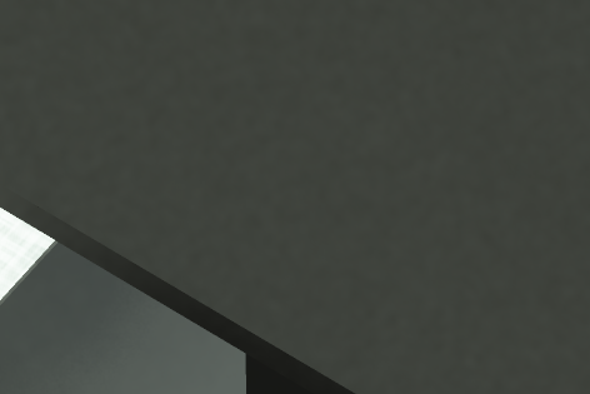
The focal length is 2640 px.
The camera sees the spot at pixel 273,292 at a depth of 0.56m.
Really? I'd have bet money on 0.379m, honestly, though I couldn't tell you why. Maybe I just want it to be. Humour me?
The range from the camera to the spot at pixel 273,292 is 0.56m.
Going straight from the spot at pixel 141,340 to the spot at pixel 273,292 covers 0.121m.
